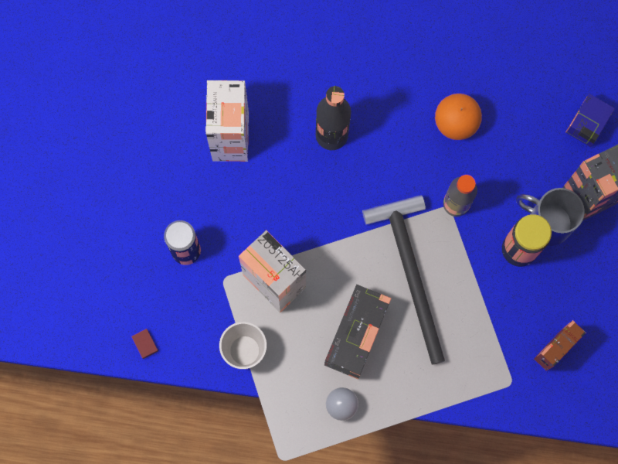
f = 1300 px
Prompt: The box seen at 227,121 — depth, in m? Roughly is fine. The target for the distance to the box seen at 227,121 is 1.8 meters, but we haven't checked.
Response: 2.2 meters

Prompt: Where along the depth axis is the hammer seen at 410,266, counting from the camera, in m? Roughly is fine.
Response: 2.3 meters

